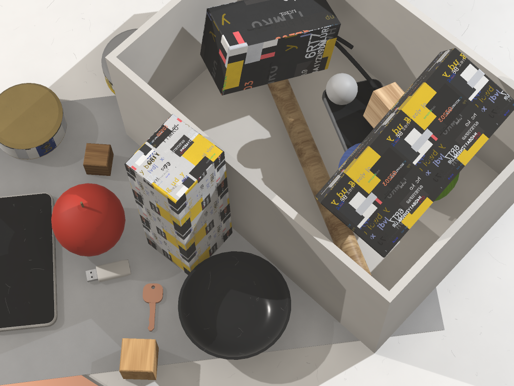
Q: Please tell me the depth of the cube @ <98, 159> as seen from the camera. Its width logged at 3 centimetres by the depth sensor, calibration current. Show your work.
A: True size = 3.0 cm (given)
Endpoints: (84, 158), (112, 160)
Size in the image = √((112 - 84)² + (160 - 158)²) = 28 px
Focal length ≈ 1070 px
Distance from the camera = focal length × true size / size in the image = 1070 × 3.0 / 28 = 114.6 cm
